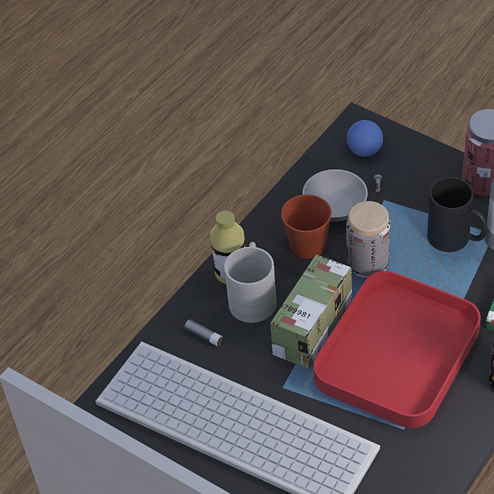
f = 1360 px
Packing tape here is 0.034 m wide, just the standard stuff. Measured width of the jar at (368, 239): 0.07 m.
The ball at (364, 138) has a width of 0.06 m.
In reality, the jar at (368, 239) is 0.07 m wide.
